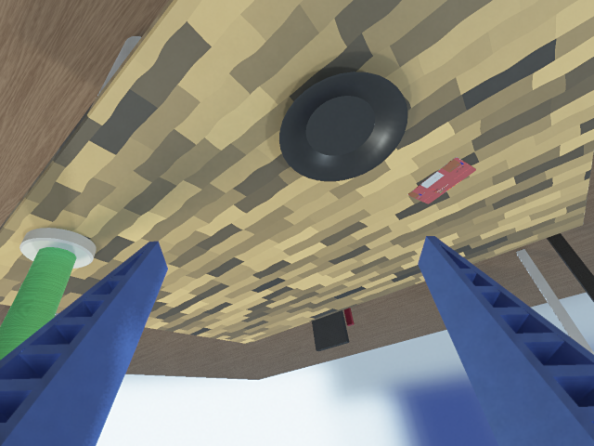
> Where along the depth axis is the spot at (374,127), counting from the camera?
13.2 inches
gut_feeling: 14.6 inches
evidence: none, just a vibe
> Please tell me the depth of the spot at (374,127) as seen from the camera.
13.2 inches
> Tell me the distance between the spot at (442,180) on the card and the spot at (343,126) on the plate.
7.8 inches
